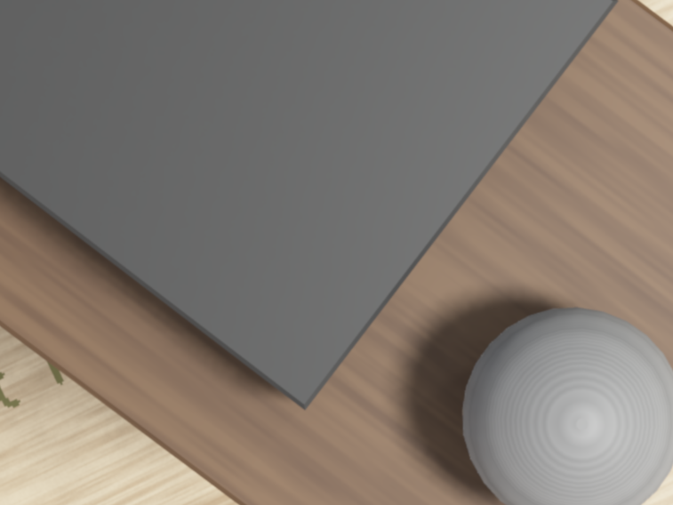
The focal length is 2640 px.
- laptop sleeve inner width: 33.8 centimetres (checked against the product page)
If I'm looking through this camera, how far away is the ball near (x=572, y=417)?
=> ~45.7 centimetres
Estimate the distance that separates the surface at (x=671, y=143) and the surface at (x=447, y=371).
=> ~6 centimetres
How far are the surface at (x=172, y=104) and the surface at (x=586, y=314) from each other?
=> ~8.3 centimetres
